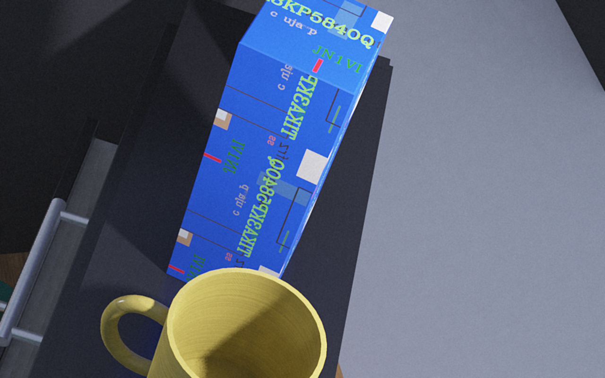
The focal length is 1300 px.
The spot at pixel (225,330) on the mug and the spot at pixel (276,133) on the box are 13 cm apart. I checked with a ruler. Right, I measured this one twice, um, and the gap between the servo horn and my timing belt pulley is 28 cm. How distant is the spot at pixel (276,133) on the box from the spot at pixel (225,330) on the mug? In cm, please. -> 13
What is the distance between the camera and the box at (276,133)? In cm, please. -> 72.4
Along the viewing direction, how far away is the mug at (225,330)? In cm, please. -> 77.6
